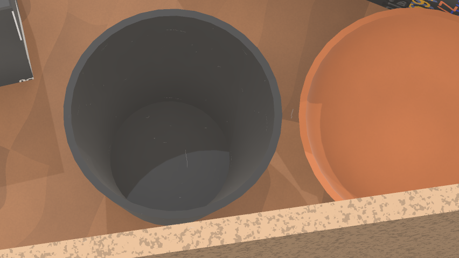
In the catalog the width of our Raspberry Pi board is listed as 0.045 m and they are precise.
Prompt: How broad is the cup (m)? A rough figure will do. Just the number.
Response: 0.08

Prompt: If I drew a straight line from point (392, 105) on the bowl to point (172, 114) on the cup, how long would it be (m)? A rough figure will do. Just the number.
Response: 0.1

